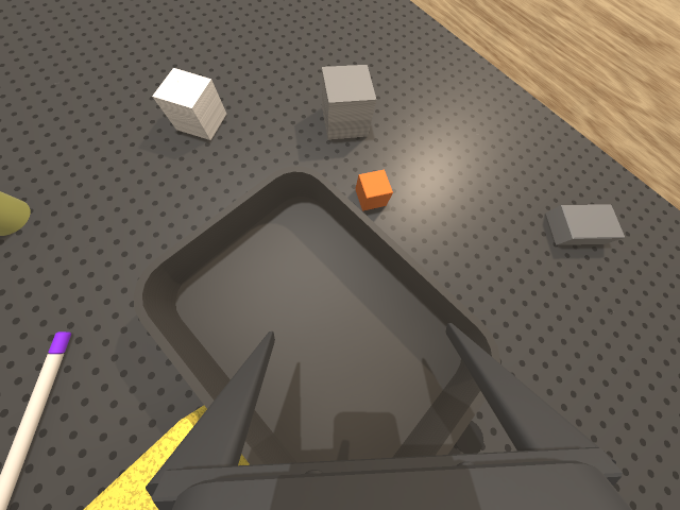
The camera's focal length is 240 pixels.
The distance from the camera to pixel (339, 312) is 18.8 cm.
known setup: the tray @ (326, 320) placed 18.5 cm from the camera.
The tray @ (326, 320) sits 18.5 cm from the camera.
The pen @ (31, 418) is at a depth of 15.2 cm.
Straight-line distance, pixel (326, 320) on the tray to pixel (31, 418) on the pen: 19.4 cm.
